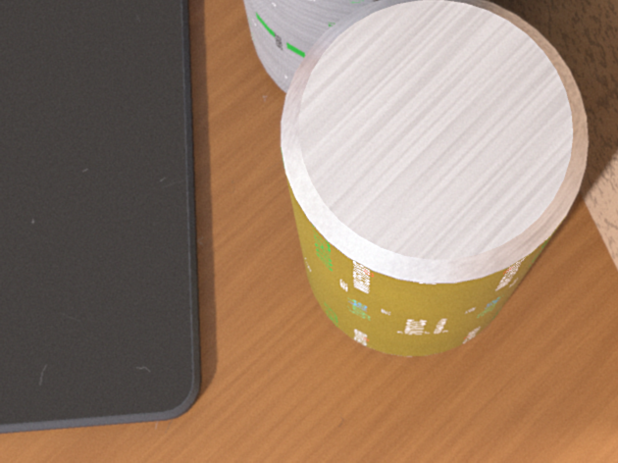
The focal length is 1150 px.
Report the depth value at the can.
0.24 m

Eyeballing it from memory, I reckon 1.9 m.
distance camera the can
0.24 m

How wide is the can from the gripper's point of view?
0.06 m

